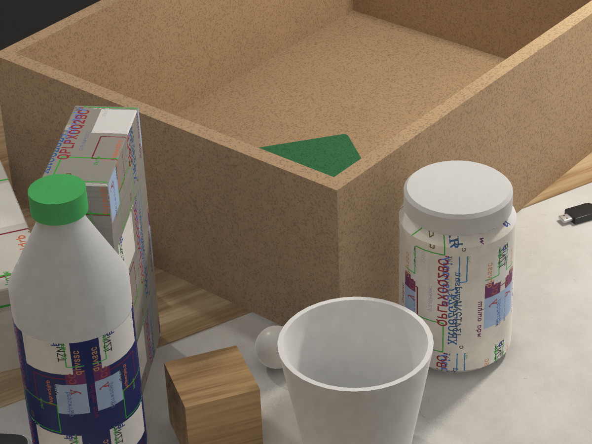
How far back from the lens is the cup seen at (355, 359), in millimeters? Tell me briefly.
It's roughly 964 millimeters from the lens.

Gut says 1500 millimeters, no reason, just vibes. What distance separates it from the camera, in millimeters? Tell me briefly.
964 millimeters from the camera.

